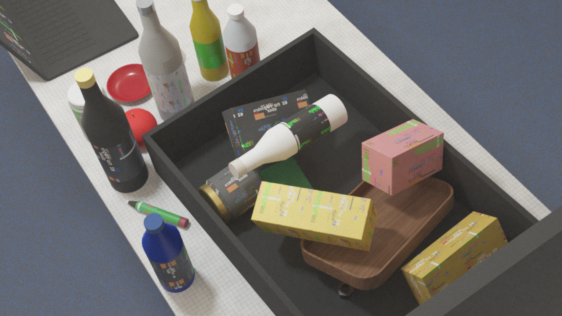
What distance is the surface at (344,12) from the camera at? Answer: 285.3cm
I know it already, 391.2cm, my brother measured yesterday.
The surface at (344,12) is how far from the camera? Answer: 391.2cm
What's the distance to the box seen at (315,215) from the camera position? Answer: 163.3cm
